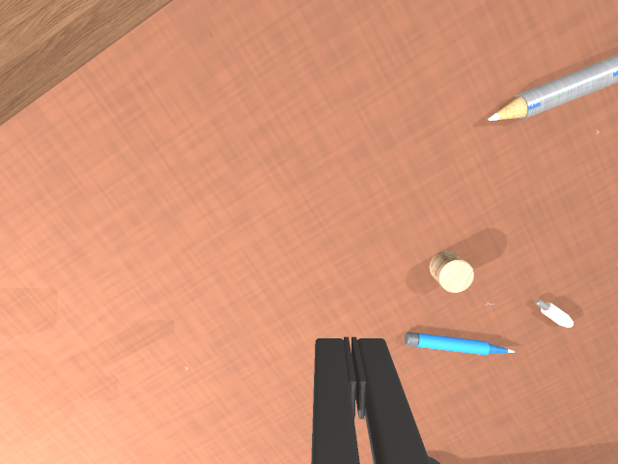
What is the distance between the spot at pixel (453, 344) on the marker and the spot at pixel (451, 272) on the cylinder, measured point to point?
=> 2.9 inches
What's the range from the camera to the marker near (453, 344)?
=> 11 inches
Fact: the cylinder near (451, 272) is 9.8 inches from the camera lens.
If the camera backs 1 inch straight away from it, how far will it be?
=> 10.8 inches
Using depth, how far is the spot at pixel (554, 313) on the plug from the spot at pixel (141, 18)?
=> 46.8 inches
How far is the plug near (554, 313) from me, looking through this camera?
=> 10.6 inches
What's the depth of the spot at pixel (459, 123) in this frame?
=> 9.8 inches
